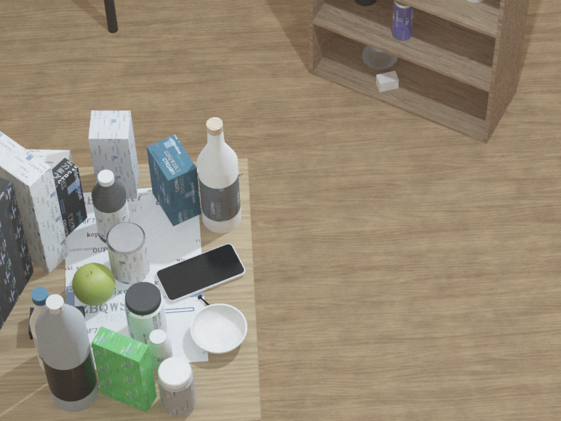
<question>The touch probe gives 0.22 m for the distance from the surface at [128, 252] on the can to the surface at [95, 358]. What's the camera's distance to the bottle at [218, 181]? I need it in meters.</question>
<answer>3.05 m from the camera.</answer>
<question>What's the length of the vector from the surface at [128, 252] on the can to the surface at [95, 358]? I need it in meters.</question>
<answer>Straight line: 0.22 m.</answer>
